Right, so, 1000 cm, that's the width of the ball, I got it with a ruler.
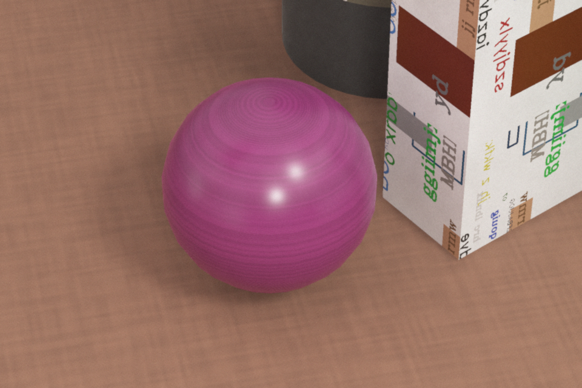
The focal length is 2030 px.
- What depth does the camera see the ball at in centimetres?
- Its depth is about 59.5 cm.
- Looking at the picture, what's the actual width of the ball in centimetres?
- That 1000 cm doesn't fit this picture. I'd estimate 6.5 cm.
